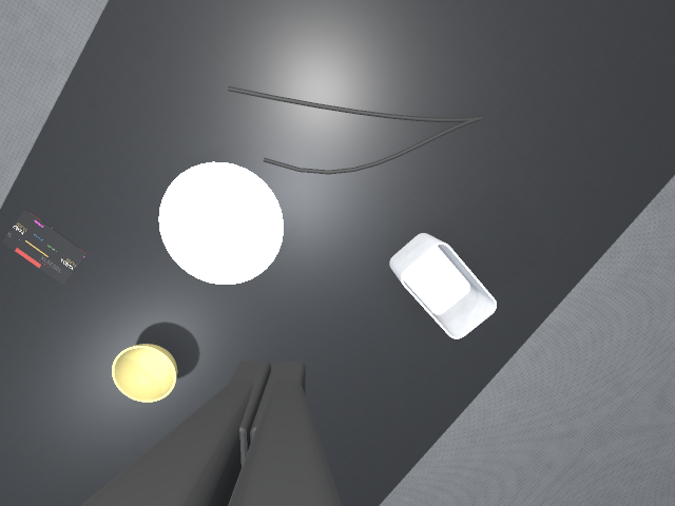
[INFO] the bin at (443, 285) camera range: 0.429 metres
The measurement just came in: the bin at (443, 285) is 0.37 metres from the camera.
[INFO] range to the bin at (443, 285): 0.37 metres
